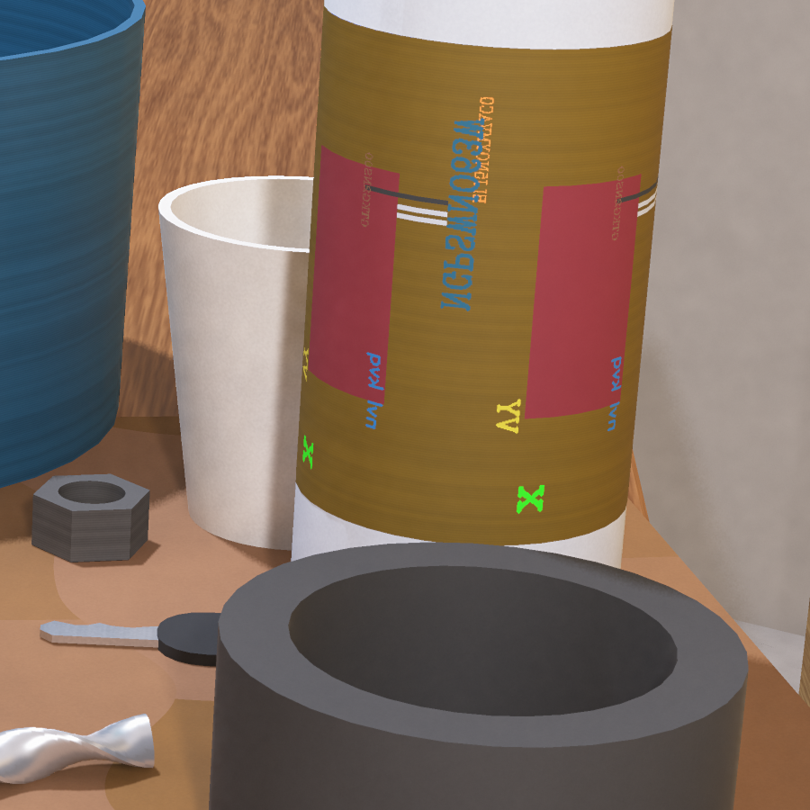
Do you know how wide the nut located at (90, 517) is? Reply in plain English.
I'd put it at 29 mm.
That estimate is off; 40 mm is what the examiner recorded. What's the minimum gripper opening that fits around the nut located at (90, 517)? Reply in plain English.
I'll go with the given 40 mm.
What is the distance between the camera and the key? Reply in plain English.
It's 1003 mm away.
